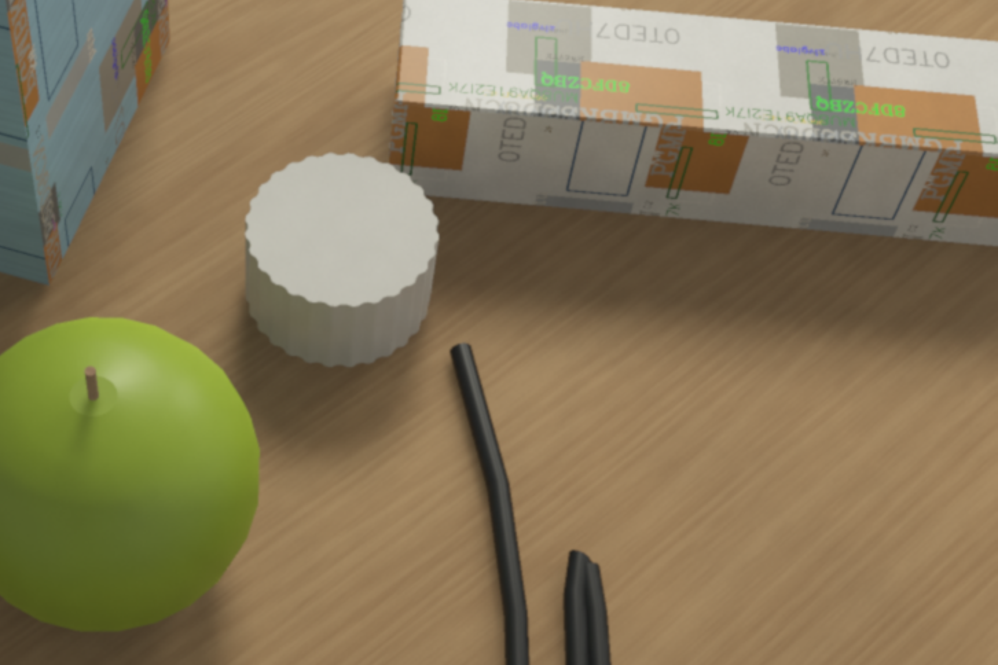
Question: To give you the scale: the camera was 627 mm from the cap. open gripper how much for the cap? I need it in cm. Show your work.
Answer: Depth = 62.7 cm (given)
Edge pixels: (246, 260), (435, 260)
Size in pixels = 435 − 246 = 189 px
Focal length ≈ 1820 px
Physical size = depth × size in pixels ÷ focal length = 62.7 × 189 ÷ 1820 = 6.5 cm
